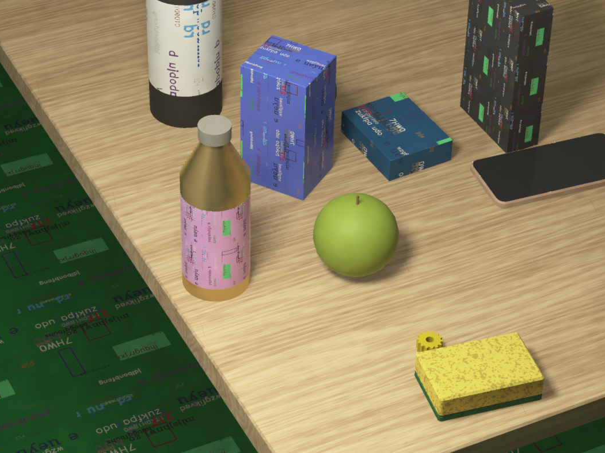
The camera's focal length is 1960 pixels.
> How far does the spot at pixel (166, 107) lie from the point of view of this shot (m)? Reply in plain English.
That's 2 m.
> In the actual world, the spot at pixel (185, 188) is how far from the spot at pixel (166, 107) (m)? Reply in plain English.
0.3 m or so.
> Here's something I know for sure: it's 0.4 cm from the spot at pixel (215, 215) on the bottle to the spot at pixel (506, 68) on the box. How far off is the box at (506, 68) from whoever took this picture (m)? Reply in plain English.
1.9 m, roughly.
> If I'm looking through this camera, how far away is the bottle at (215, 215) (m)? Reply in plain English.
Close to 1.8 m.
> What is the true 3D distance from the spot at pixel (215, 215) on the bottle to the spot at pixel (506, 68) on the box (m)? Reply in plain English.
Roughly 0.4 m. The 0.4 cm figure must have the wrong number or unit.
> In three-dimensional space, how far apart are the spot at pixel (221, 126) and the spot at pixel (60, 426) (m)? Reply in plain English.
Just about 1.1 m.
